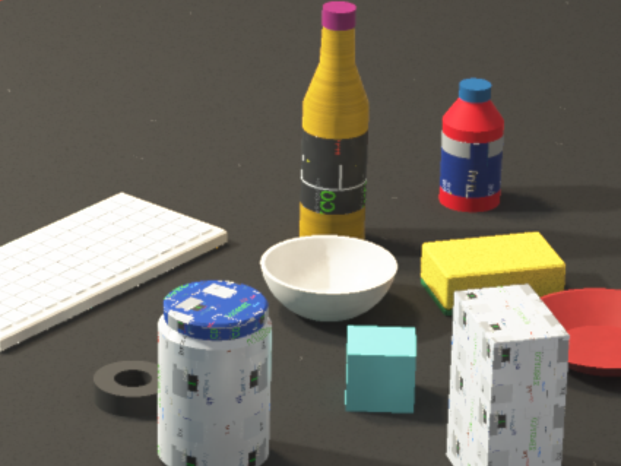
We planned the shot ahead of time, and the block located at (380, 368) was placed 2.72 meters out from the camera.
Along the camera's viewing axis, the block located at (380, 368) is 2.72 meters out.
